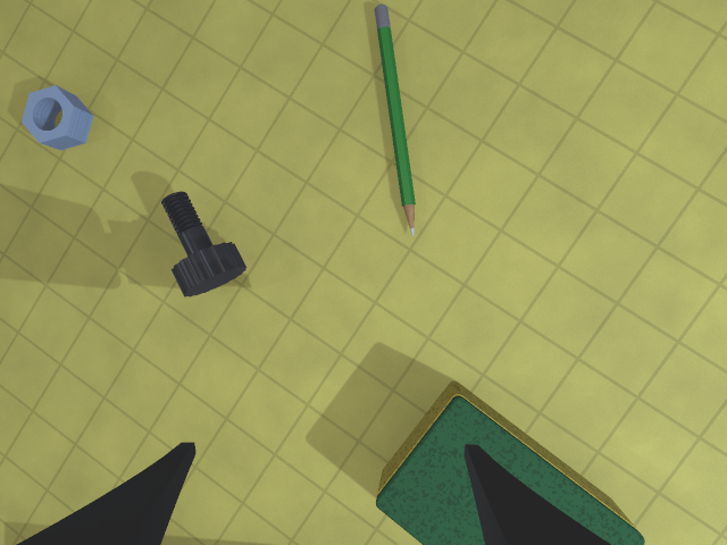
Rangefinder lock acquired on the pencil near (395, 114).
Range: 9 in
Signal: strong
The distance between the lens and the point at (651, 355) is 9 in.
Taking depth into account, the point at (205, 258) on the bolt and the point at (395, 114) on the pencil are 5 in apart.
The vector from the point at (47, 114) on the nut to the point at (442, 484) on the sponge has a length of 11 in.
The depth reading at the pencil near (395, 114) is 9 in.
